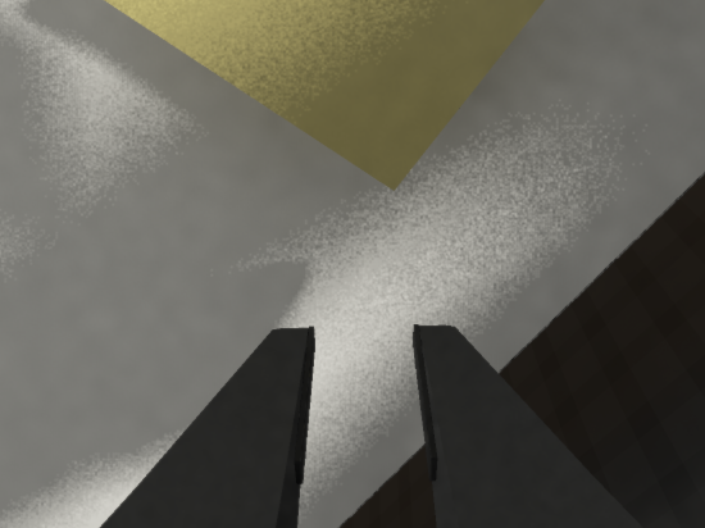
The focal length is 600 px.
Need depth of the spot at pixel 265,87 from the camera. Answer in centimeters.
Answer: 9.5
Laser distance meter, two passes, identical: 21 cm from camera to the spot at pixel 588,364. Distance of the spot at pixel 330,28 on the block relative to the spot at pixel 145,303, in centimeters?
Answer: 10.4
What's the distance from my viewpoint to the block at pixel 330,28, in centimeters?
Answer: 8.9
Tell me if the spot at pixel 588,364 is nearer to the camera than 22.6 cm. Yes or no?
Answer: yes
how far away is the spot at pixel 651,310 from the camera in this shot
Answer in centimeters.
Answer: 19.7
